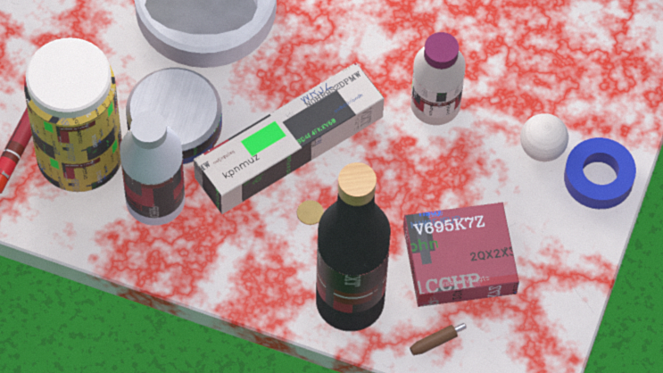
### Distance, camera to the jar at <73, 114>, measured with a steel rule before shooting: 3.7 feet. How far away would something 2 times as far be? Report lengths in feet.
7.4

